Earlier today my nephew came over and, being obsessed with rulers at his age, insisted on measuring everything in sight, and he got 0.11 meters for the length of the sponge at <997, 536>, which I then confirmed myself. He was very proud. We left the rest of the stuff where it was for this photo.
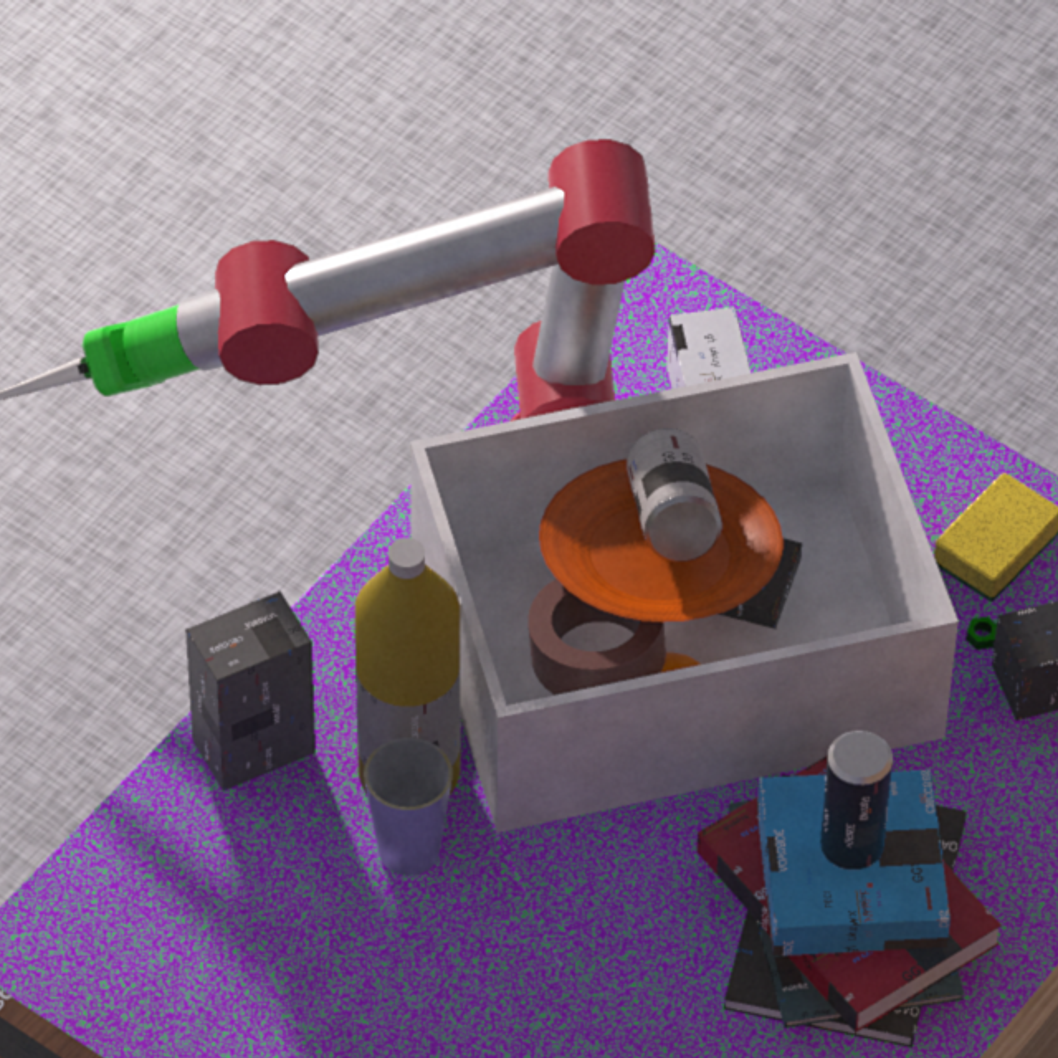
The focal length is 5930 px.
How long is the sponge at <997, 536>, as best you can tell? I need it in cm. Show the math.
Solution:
Physical size = 11.0 cm (given)
So the length is 11.0 cm.
